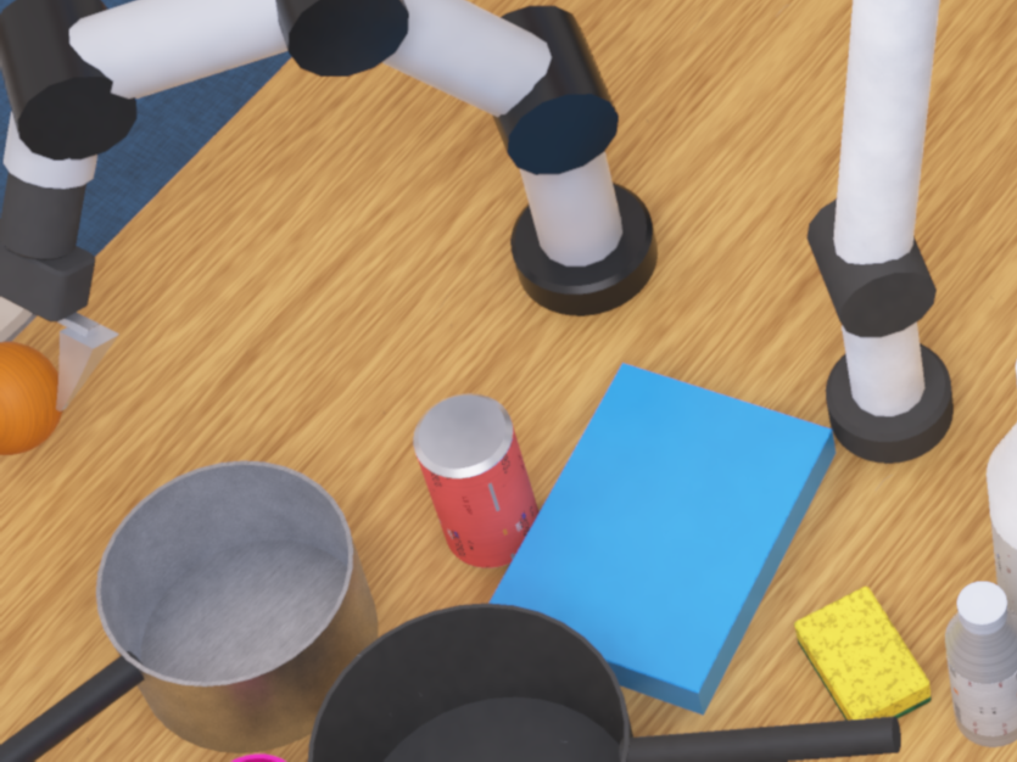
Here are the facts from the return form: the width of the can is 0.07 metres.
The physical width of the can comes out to 0.07 metres.
